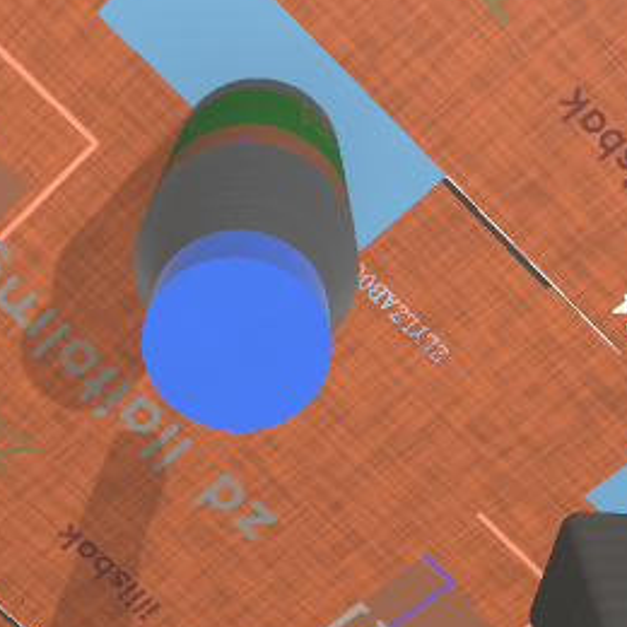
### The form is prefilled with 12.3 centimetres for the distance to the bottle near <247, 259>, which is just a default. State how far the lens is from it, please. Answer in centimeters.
15.9 centimetres, roughly.

